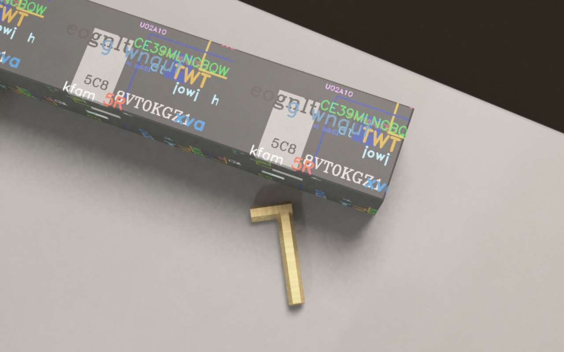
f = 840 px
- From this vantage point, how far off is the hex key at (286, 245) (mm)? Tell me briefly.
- The range from the camera to the hex key at (286, 245) is 385 mm.
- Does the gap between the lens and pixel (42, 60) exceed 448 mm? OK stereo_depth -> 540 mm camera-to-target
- yes
